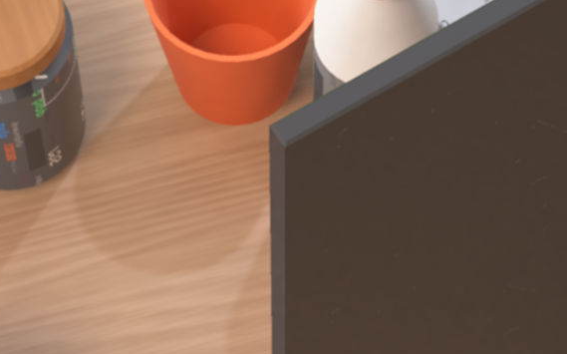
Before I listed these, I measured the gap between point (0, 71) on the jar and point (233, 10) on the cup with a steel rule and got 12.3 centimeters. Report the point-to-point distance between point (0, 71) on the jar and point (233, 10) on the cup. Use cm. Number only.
12.3
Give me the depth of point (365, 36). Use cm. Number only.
80.8
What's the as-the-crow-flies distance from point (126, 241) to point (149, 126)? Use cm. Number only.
4.7
